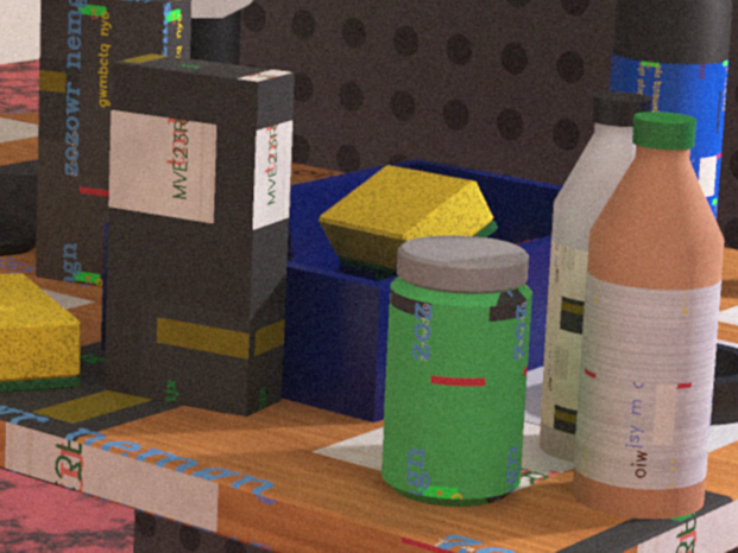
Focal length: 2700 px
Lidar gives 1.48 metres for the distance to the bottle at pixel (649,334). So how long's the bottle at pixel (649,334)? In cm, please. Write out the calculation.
Distance = 148.0 cm, as given
Edge pixels: (636, 518), (665, 113)
Span in the image = sqrt((665 - 636)^2 + (518 - 113)^2) = 406 px
Physical span = distance * span in the image / focal length = 148.0 * 406 / 2700 = 22.3 cm
